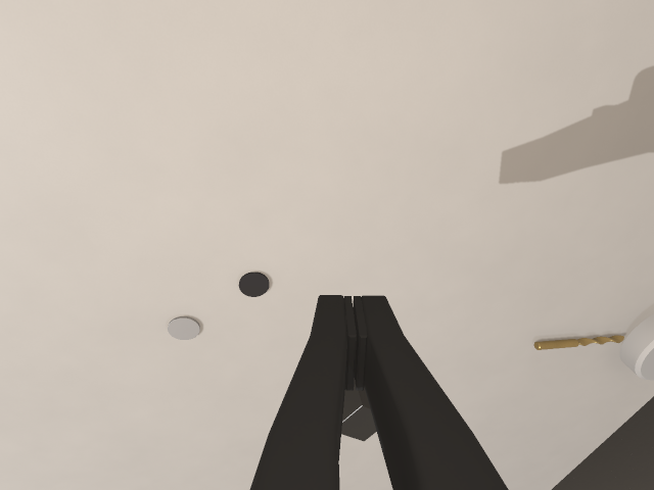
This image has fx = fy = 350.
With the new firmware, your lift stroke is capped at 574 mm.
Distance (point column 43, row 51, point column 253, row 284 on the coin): 154 mm.
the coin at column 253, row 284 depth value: 231 mm.
